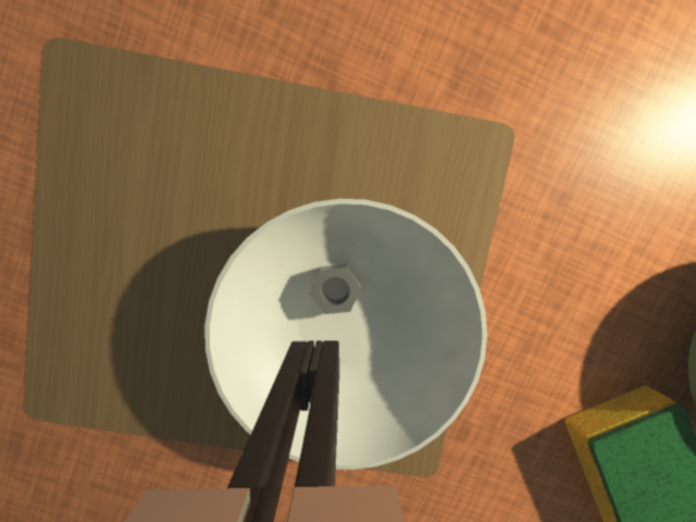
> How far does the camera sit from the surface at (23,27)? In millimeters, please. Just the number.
237
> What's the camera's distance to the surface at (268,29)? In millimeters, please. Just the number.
240
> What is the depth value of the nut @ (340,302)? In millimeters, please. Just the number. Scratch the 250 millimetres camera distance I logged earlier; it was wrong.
249
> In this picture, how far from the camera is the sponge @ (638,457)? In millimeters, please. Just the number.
253
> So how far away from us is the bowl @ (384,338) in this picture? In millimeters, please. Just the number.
267
